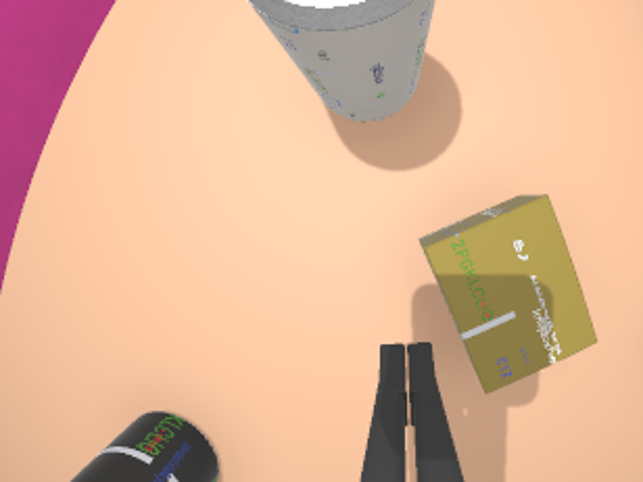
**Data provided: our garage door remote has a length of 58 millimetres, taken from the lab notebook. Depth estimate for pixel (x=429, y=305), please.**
The camera is 226 millimetres from pixel (x=429, y=305).

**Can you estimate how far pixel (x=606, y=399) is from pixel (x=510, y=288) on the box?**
Somewhere around 120 millimetres.

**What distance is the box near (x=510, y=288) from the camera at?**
It's roughly 175 millimetres from the lens.

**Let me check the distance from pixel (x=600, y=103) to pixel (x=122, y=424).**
My estimate is 350 millimetres.

